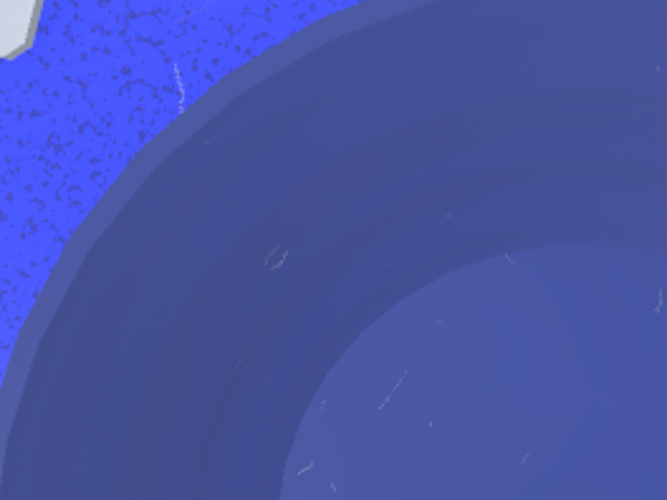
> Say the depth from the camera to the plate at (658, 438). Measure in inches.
About 4.5 inches.
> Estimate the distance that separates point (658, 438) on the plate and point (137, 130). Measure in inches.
About 3.7 inches.
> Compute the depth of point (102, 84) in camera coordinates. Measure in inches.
About 5.3 inches.
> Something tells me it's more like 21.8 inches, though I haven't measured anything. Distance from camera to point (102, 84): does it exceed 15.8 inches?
No.
